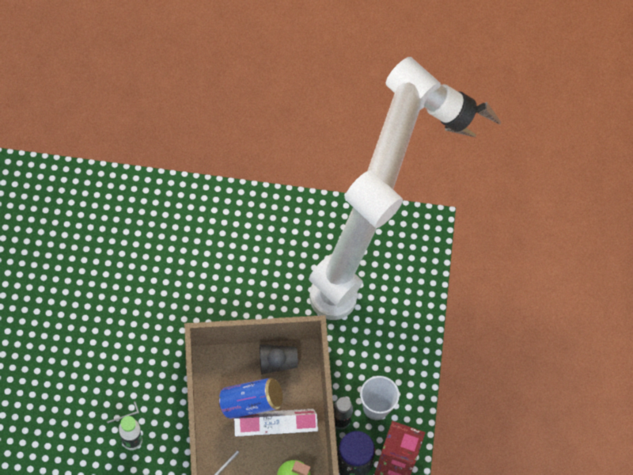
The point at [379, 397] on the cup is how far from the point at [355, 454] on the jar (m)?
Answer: 0.21 metres.
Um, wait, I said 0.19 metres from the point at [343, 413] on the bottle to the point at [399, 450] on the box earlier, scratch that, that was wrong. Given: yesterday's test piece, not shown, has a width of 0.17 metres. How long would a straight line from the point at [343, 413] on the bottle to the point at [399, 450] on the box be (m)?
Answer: 0.18 metres.
